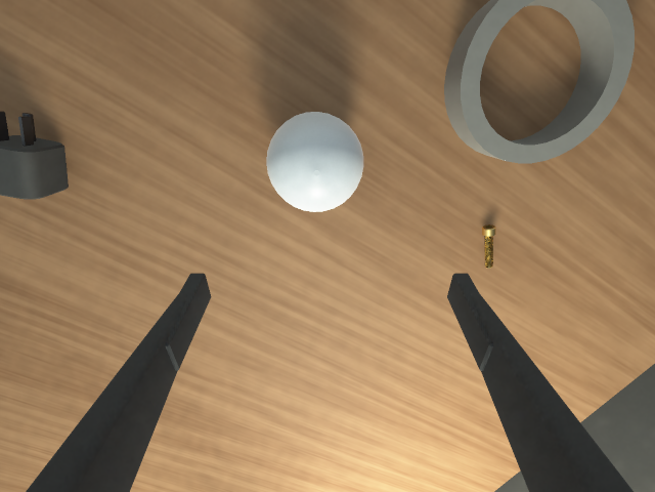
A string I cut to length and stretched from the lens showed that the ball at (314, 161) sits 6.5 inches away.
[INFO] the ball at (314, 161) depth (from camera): 6.5 inches
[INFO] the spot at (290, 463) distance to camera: 13.6 inches
